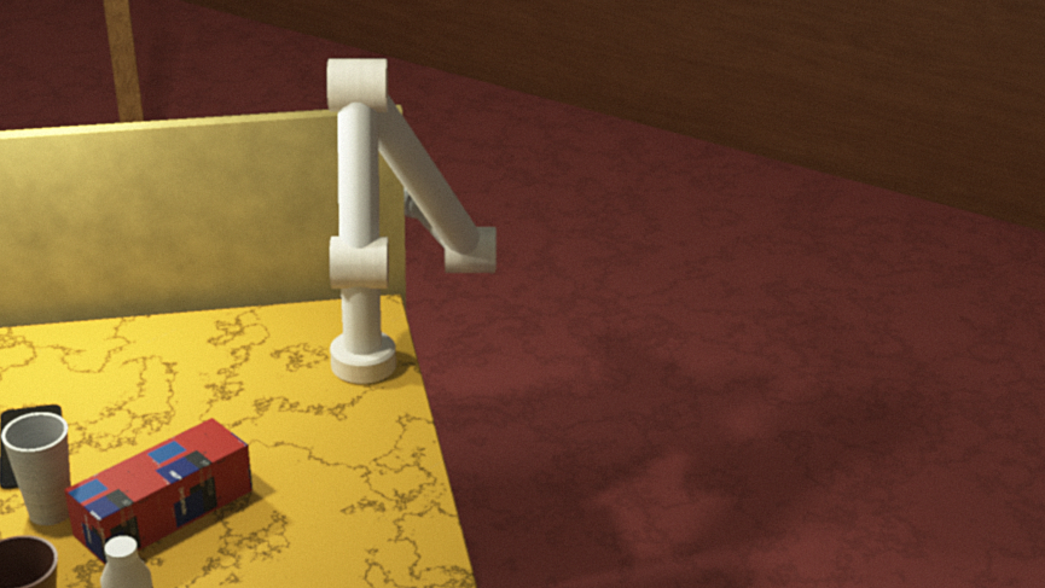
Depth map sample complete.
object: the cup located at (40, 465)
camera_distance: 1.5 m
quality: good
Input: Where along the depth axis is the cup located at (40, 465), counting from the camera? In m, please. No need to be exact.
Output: 1.5 m
